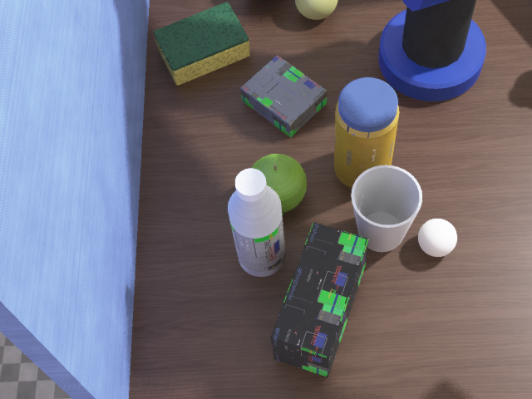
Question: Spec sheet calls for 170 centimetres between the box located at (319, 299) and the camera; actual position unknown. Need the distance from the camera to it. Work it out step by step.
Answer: Actual span ≈ 15.2 cm
Opposite edges: (296, 367), (341, 230)
Span in the image = √((341 − 296)² + (367 − 230)²) = 144 px
Focal length ≈ 820 px
Depth = focal length × actual span ÷ span in the image = 820 × 15.2 ÷ 144 = 86.6 cm
